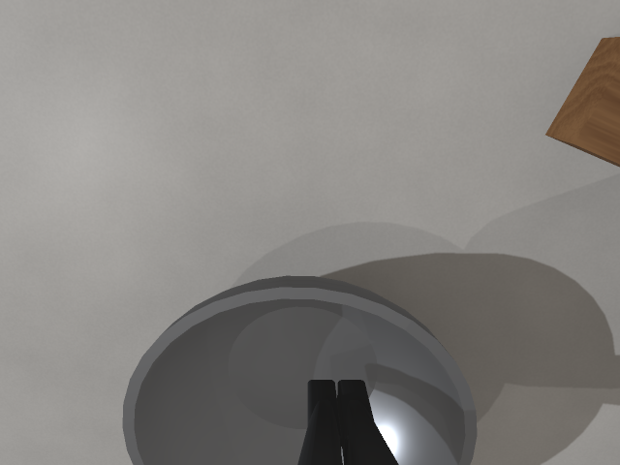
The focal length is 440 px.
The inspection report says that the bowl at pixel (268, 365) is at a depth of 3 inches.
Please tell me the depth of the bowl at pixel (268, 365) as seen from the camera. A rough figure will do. 3 inches.
